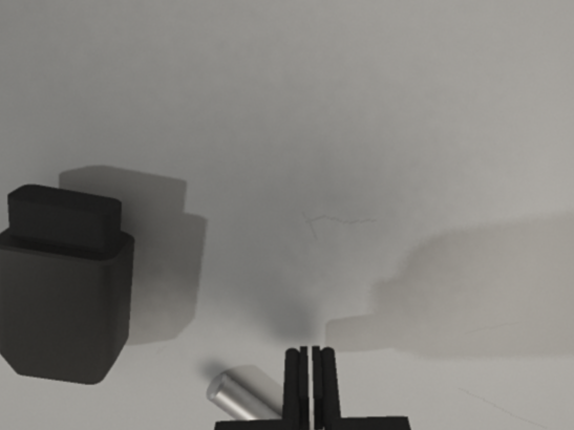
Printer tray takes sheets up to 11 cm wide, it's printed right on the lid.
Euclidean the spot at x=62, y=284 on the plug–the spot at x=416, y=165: 7 cm
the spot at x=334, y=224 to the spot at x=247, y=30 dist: 4 cm
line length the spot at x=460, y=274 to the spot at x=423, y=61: 5 cm
